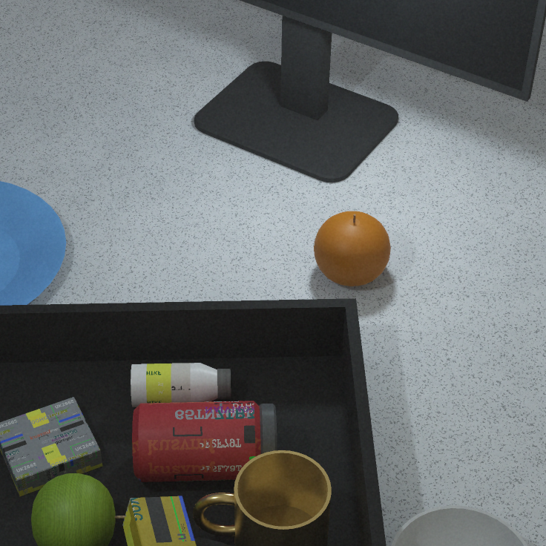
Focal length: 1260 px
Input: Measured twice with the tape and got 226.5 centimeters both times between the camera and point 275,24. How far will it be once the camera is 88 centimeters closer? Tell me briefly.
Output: That comes to 138.5 centimeters.
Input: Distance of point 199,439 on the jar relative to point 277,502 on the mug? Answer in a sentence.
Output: The direct distance between point 277,502 on the mug and point 199,439 on the jar works out to 12.3 centimeters.
